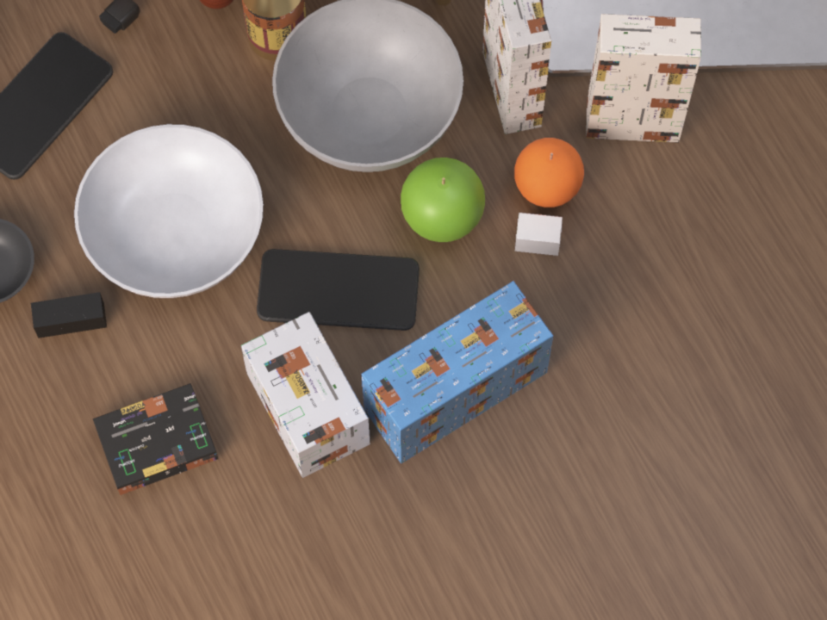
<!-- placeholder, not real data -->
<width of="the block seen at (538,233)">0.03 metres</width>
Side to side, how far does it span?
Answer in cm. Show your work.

Distance from the camera ≈ 204.3 cm
Endpoints: (516, 231), (560, 236)
Apparent span = sqrt((560 - 516)^2 + (236 - 231)^2) = 44 px
Focal length ≈ 2150 px
Real span = distance from the camera * apparent span / focal length = 204.3 * 44 / 2150 = 4.2 cm
